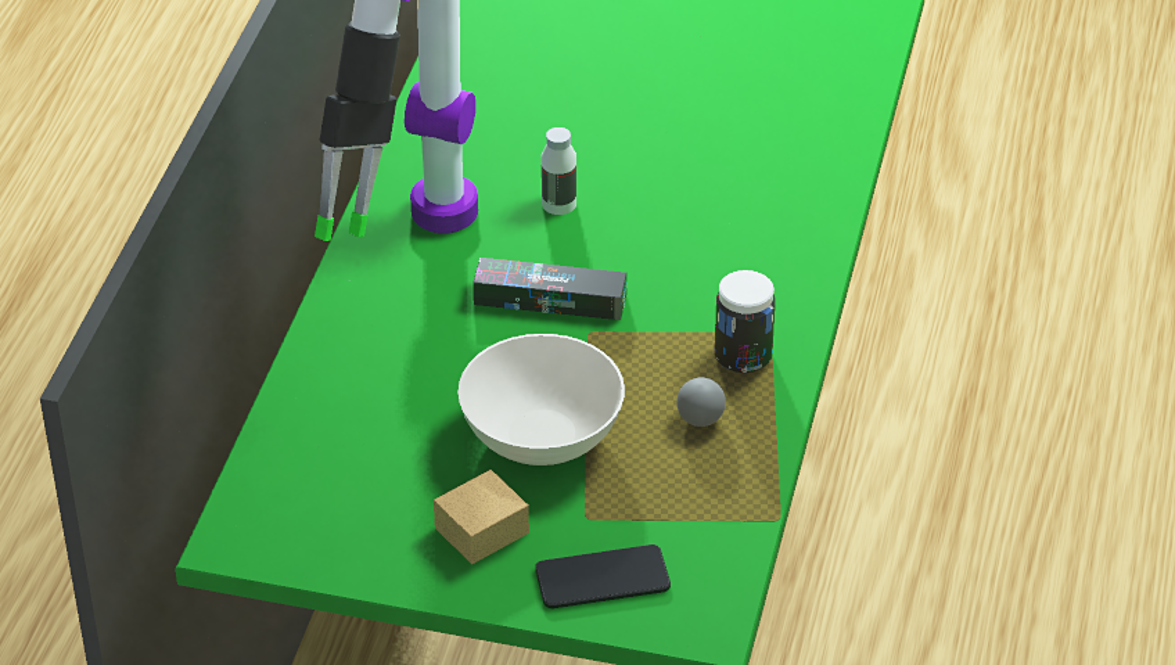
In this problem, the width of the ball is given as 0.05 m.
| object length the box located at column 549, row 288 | 0.17 m |
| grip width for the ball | 0.05 m |
